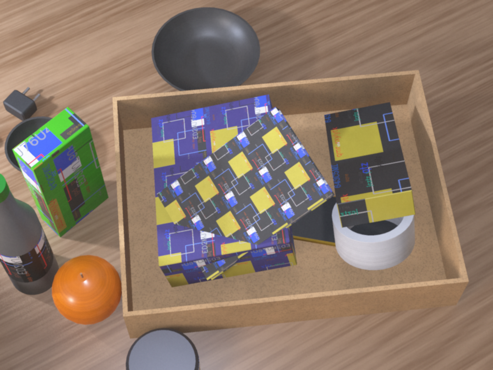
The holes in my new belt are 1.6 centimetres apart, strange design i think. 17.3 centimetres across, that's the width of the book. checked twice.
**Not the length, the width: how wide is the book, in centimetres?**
17.3

